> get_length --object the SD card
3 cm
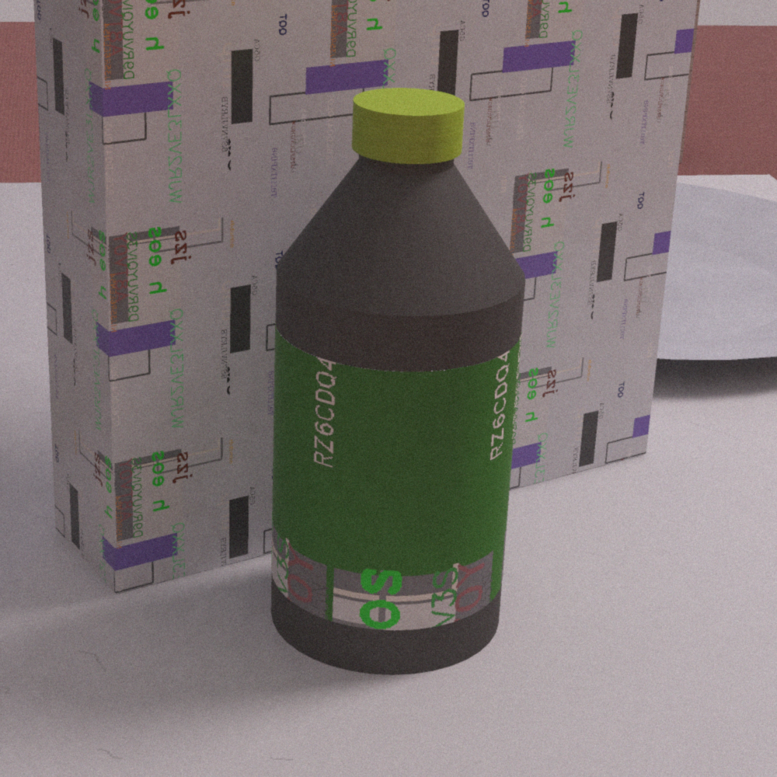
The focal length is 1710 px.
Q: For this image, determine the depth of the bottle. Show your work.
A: Real size ≈ 6.8 cm
Edge pixels: (274, 378), (517, 383)
Apparent size = √((517 − 274)² + (383 − 378)²) = 243 px
Distance = focal length × real size ÷ apparent size = 1710 × 6.8 ÷ 243 = 47.9 cm
